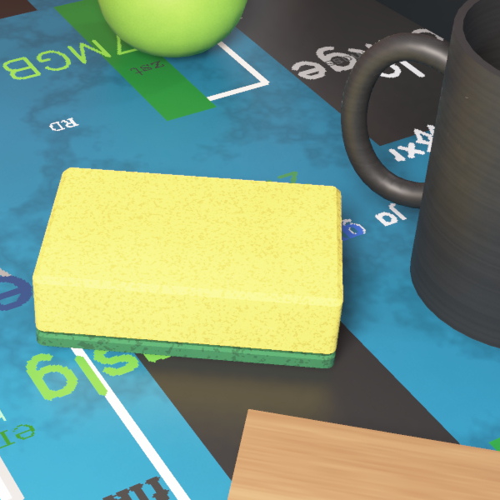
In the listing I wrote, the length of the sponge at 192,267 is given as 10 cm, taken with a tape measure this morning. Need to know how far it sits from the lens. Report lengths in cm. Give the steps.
True span: about 10.0 cm (your figure)
Opposite edges: (38, 256), (341, 278)
Span in the image = sqrt((341 - 38)^2 + (278 - 256)^2) = 304 px
Focal length: about 1230 px
Depth = focal length * true span / span in the image = 1230 * 10.0 / 304 = 40.5 cm
